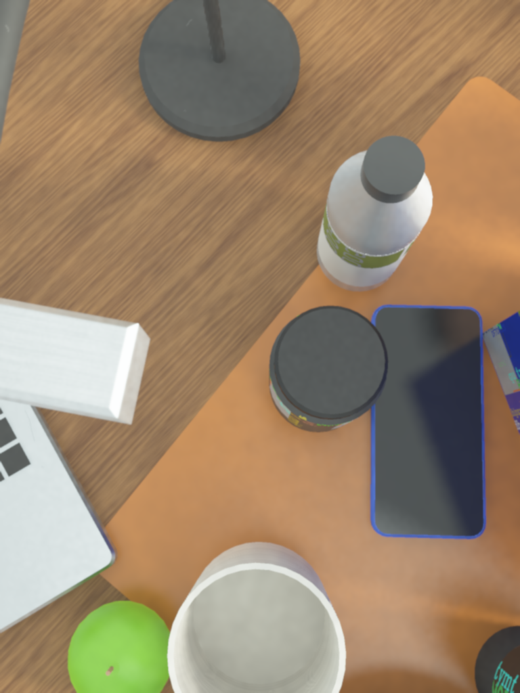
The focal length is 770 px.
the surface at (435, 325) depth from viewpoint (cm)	50.9
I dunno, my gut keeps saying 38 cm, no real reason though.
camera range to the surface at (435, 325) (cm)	50.9
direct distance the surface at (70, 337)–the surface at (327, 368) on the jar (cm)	21.3
